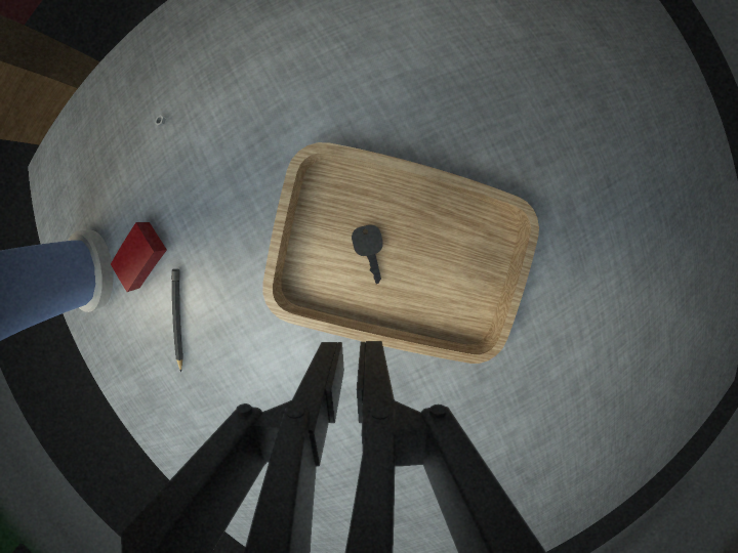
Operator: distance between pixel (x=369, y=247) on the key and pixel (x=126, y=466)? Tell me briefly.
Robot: About 2533 mm, straight-line.
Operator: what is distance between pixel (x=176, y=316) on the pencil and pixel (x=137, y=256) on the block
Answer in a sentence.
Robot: That's roughly 66 mm.
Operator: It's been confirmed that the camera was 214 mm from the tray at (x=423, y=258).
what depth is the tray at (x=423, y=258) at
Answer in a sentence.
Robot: You said it's 214 mm.
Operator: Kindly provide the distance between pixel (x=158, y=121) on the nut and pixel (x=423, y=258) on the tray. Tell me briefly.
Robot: Straight line: 274 mm.
